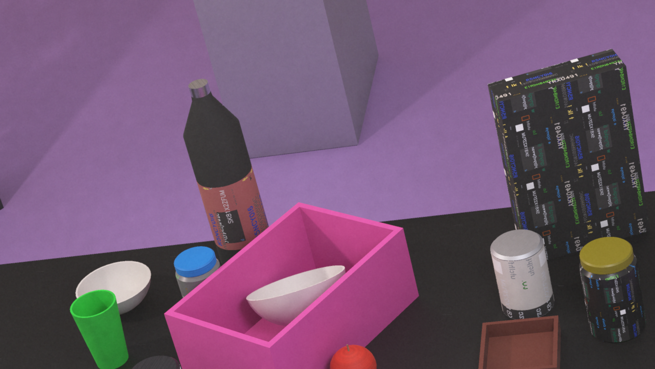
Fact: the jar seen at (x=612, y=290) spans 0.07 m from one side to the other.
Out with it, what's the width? 0.07 m
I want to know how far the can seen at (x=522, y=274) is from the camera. 2.17 m
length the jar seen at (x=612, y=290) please 0.14 m
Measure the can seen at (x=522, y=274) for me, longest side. 0.12 m
